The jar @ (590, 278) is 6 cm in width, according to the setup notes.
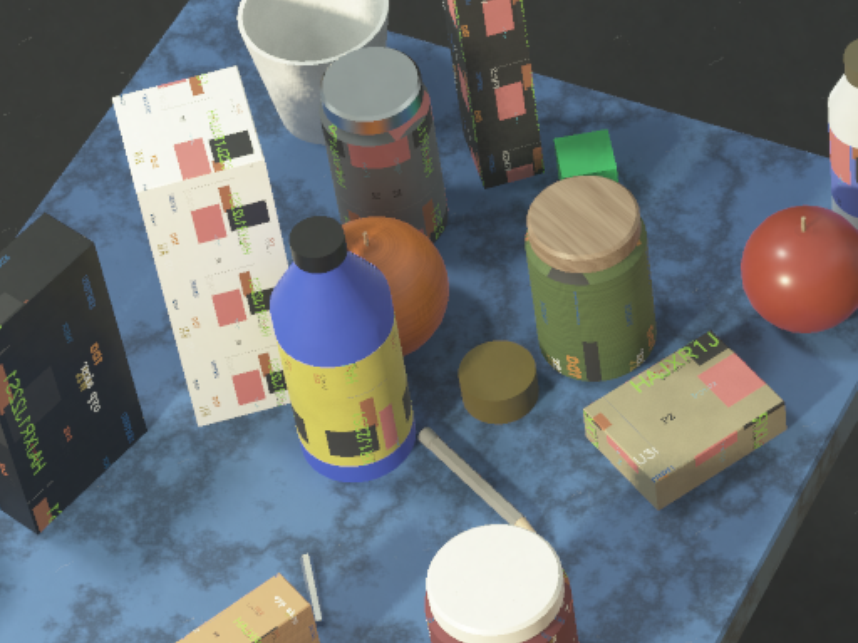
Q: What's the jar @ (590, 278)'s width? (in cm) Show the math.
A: Actual size = 6.0 cm (your figure)
So the width is 6.0 cm.
